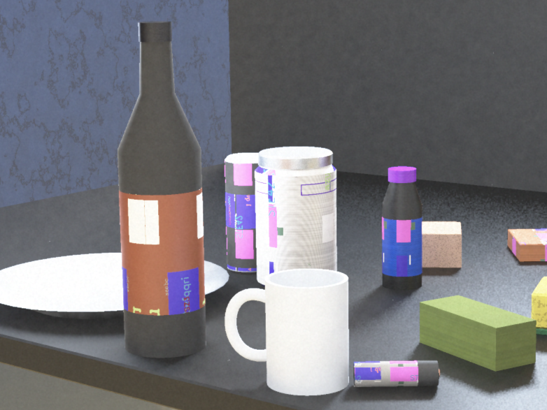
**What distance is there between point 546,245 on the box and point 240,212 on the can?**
approximately 0.36m

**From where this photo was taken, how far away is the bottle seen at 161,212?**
approximately 1.2m

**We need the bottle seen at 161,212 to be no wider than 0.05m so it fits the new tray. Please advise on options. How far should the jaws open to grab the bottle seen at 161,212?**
approximately 0.07m

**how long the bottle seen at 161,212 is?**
approximately 0.3m

